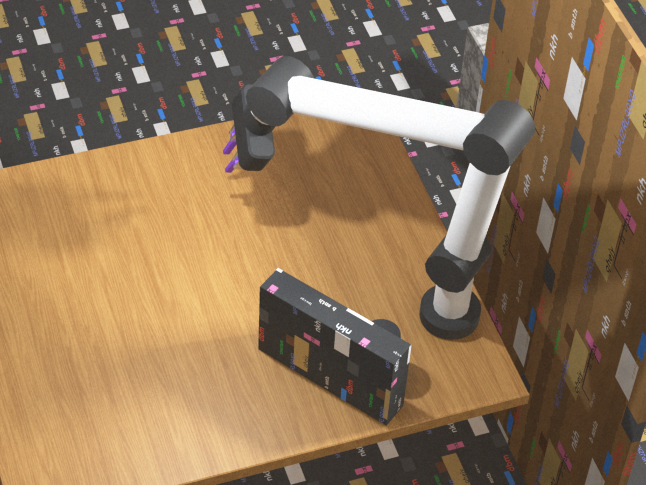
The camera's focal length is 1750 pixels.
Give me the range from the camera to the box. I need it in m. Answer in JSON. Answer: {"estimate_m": 3.01}
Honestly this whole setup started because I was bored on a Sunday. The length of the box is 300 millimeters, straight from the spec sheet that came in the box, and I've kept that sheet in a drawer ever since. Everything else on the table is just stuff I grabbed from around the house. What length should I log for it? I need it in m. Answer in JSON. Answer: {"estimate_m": 0.3}
